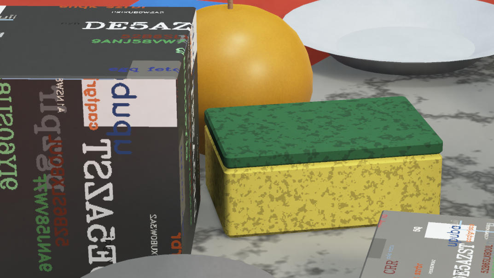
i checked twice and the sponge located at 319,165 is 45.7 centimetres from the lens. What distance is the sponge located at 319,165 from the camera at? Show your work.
Distance ≈ 45.7 cm (your figure)
So the depth is 45.7 cm.
